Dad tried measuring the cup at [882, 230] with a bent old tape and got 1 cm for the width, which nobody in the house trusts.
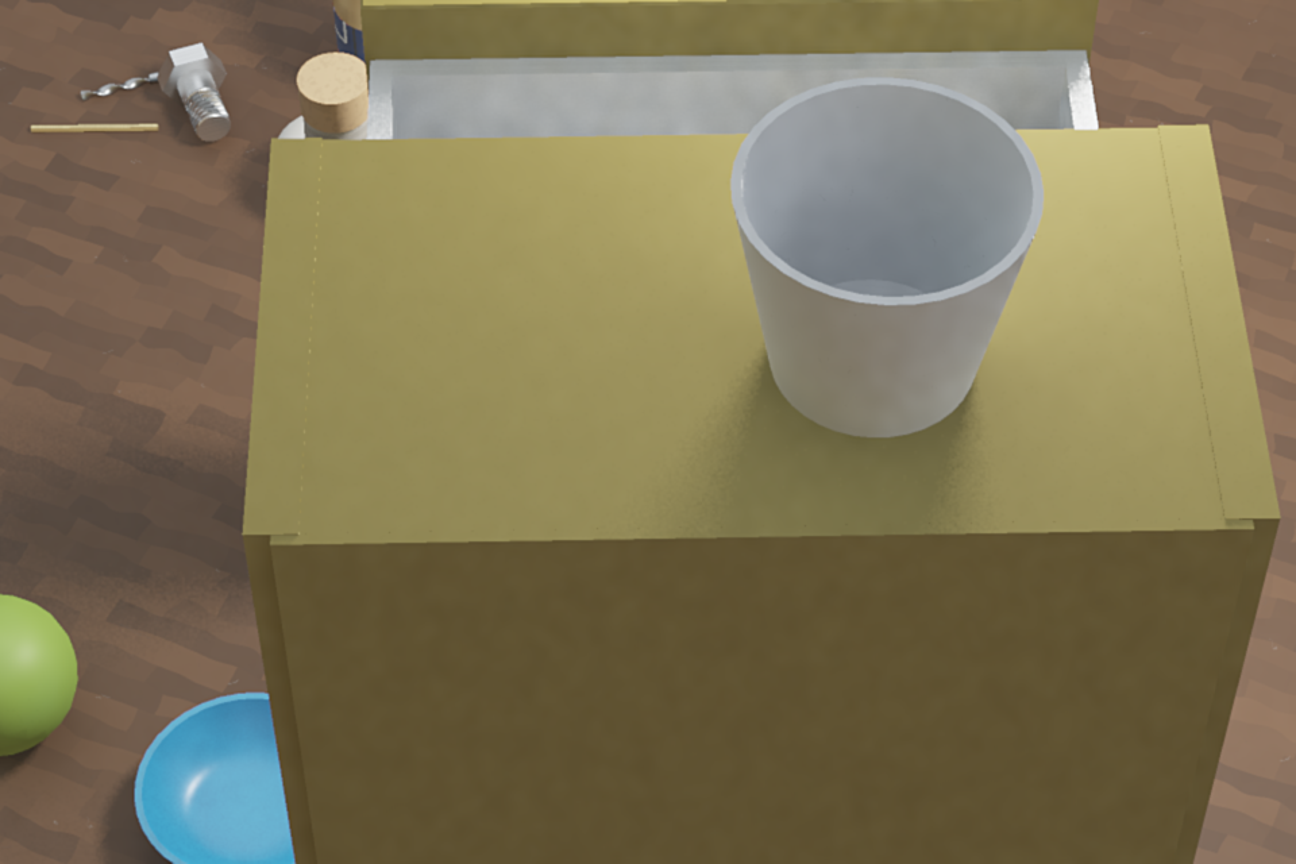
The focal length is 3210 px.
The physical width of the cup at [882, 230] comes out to 8.6 cm.
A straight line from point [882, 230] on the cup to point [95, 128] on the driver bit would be 82.4 cm long.
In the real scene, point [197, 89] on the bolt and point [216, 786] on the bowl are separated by 42.9 cm, point to point.
